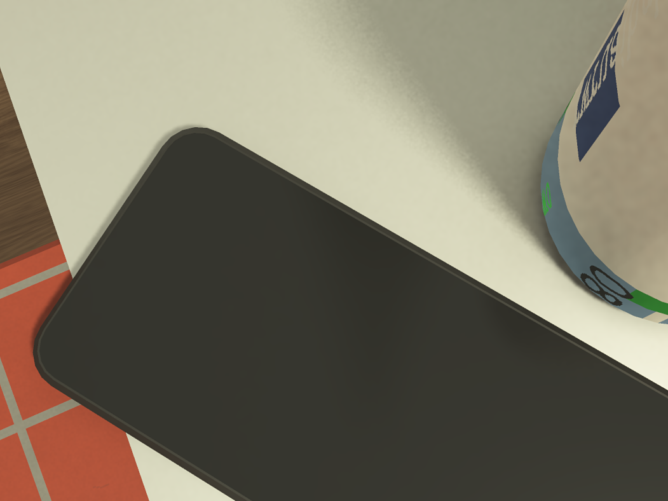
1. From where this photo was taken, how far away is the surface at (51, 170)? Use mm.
Around 223 millimetres.
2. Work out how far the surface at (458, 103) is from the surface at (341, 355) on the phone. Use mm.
It's about 69 millimetres.
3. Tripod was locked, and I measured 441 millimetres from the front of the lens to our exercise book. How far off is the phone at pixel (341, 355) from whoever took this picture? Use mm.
Maybe 203 millimetres.
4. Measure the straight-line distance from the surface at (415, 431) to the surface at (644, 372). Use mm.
About 55 millimetres apart.
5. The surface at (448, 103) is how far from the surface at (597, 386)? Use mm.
~76 millimetres
